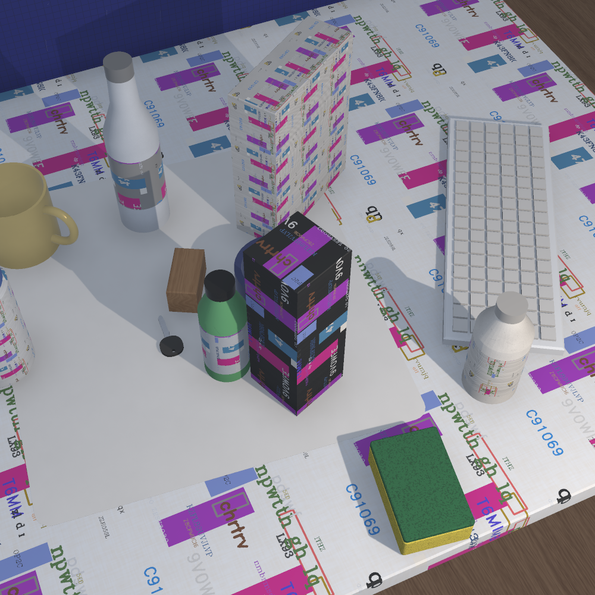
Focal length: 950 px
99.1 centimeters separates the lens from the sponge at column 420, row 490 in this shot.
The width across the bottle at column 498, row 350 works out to 6.4 centimeters.
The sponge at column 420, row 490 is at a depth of 99.1 centimeters.
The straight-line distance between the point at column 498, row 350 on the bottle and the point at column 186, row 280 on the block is 38.8 centimeters.
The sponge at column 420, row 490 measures 8.2 centimeters across.
